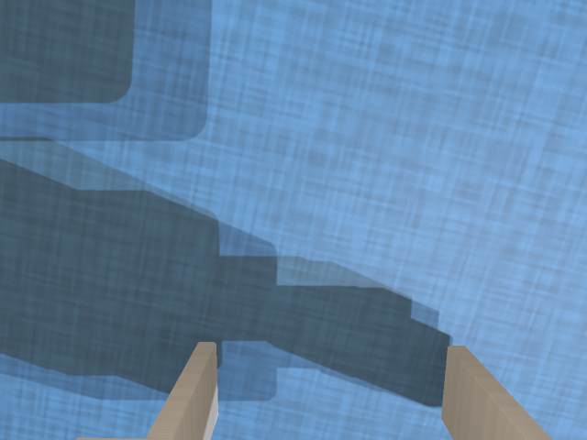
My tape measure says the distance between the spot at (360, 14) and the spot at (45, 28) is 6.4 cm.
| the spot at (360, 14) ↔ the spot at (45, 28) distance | 6.4 cm. |
